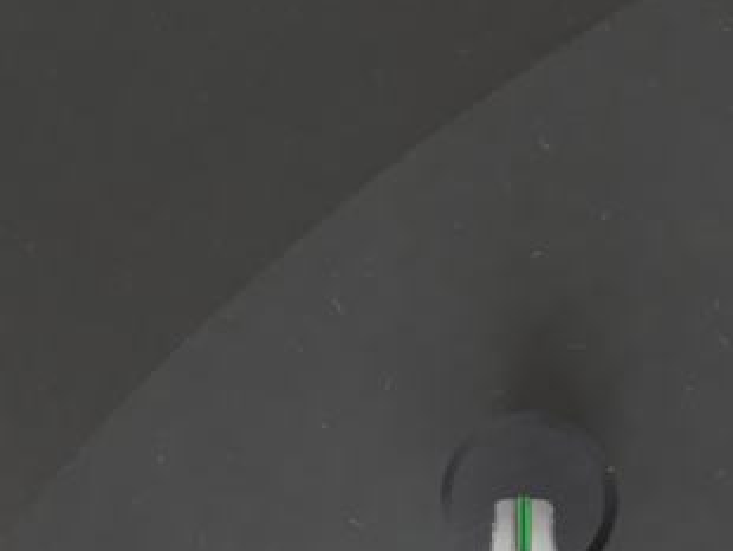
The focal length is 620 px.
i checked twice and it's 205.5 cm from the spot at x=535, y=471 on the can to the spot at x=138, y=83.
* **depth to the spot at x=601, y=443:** 28.1 cm.
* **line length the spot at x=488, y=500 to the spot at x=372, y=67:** 154.1 cm.
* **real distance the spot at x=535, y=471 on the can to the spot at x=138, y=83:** 205.5 cm.
